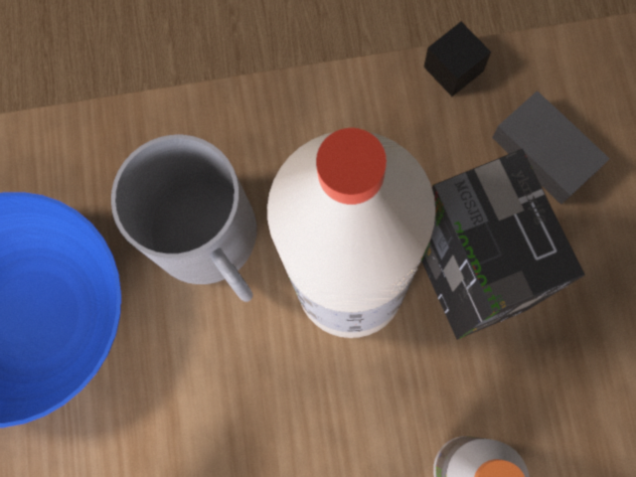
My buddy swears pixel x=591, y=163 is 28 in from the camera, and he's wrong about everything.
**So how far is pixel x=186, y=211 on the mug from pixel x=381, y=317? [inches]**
8.1 in

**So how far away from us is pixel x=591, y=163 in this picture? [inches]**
24.3 in

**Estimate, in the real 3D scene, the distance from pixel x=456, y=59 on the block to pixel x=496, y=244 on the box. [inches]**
8.7 in

